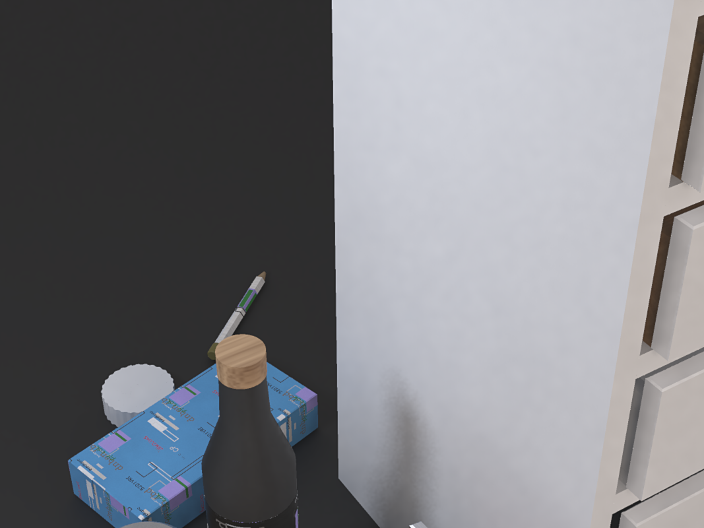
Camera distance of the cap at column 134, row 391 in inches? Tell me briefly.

40.9 inches from the camera.

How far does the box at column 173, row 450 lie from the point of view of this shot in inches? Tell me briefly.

Close to 37.8 inches.

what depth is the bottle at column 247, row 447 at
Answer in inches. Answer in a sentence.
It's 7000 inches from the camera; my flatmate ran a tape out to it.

7000 inches can't be right. It looks like about 30.6 inches.

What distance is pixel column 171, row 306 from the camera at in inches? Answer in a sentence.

Pixel column 171, row 306 sits about 45.6 inches away.

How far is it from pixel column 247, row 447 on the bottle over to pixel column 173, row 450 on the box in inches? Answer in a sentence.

They're about 7.8 inches apart.

